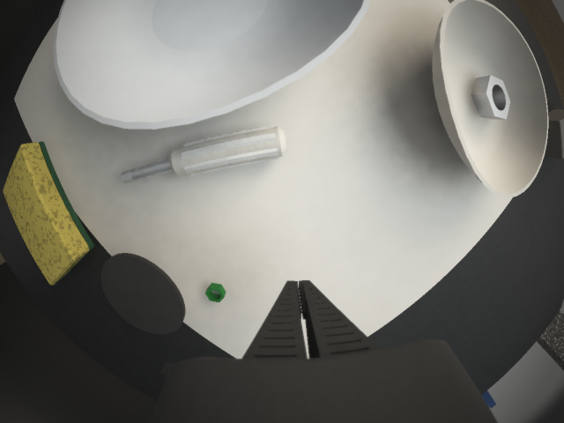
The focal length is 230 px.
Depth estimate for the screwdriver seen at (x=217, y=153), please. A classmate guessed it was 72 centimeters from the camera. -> 11.5 centimeters.
